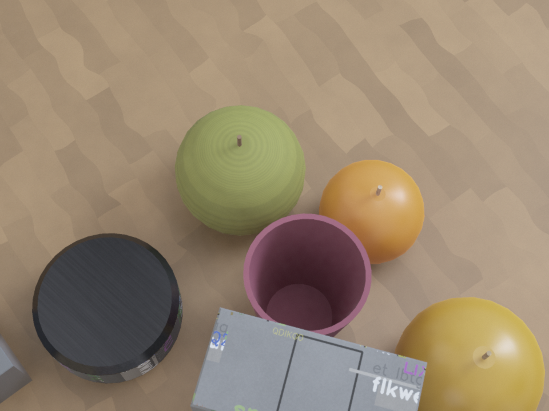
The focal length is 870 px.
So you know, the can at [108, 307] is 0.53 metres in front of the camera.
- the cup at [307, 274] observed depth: 0.557 metres
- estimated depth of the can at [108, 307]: 0.53 metres
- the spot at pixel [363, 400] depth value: 0.363 metres
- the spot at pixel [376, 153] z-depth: 0.613 metres
